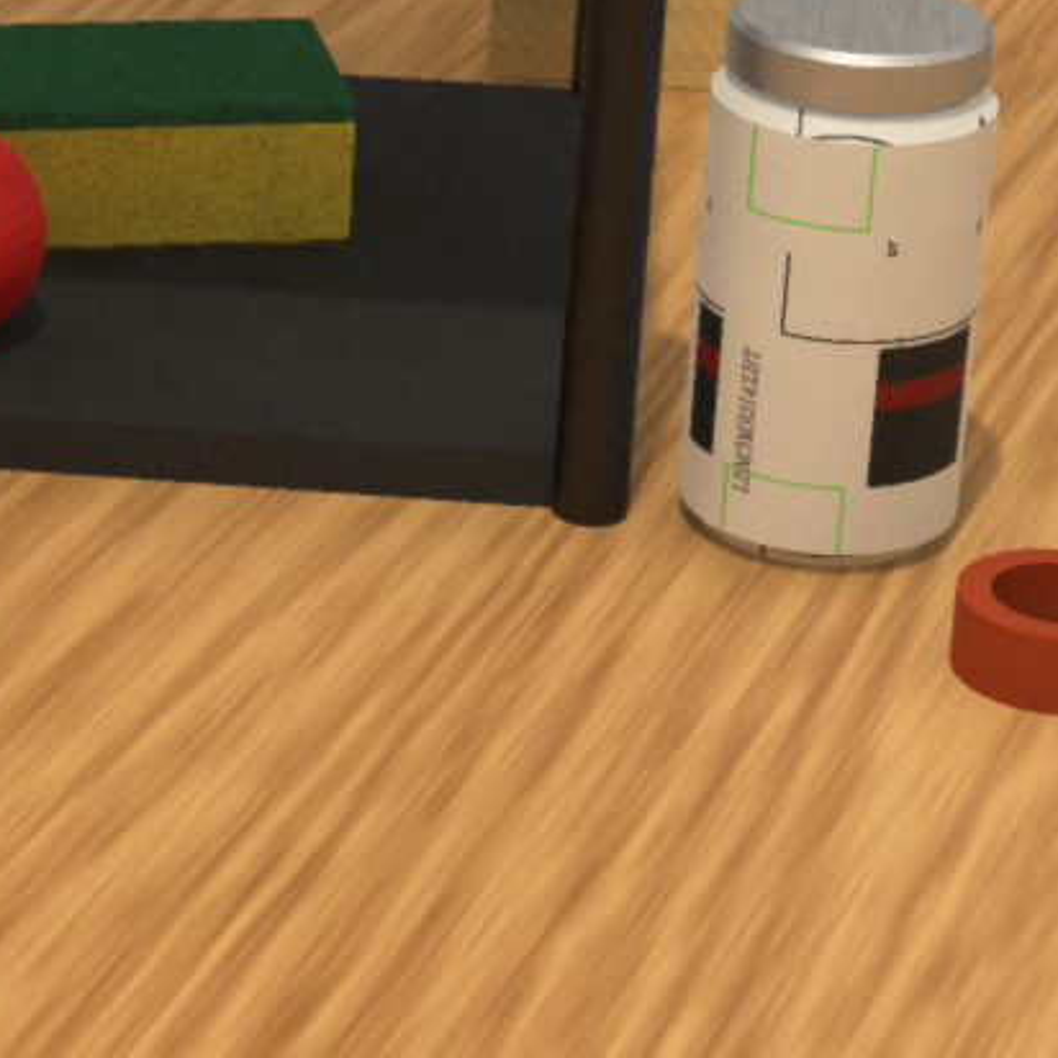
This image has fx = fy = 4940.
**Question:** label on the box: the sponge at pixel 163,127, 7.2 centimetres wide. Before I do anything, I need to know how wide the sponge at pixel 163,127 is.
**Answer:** 7.2 centimetres.

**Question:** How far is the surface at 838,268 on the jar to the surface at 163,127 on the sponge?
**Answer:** 17.2 centimetres.

